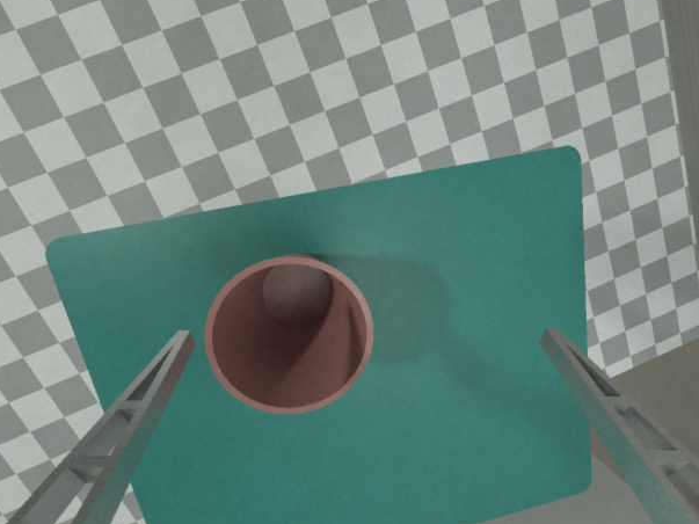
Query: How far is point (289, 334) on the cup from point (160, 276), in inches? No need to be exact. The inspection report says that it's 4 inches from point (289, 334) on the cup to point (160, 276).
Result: 4
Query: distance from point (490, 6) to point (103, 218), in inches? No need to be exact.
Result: 12
